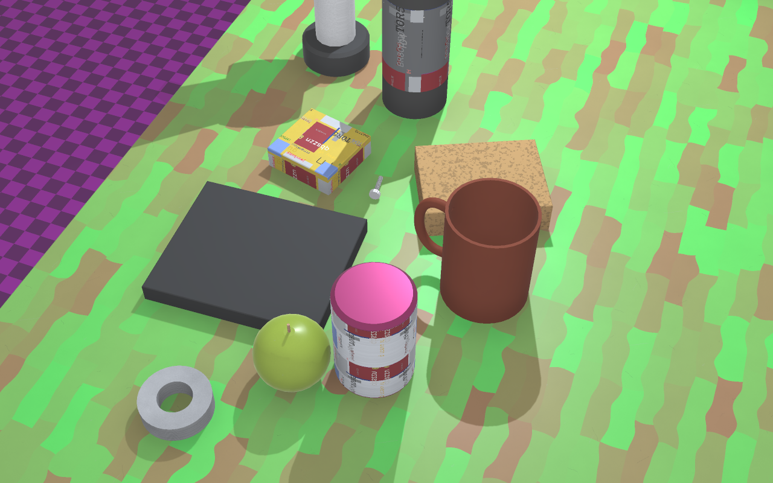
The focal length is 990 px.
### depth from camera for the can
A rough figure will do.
32in

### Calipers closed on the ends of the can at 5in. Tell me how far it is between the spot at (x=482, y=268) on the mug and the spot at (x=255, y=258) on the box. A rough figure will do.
9in

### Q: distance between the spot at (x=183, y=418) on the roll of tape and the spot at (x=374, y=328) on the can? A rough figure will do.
8in

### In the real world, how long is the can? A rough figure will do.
5in

